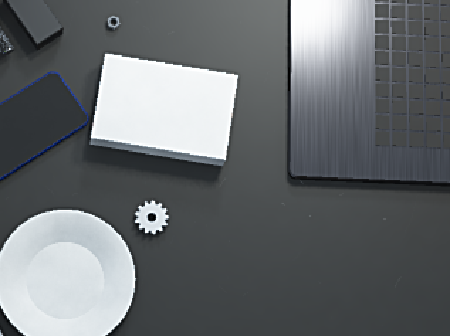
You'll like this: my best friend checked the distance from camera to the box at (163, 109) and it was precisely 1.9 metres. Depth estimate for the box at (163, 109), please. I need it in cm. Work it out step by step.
Depth = 190.0 cm (from the question)
So the depth is 190.0 cm.
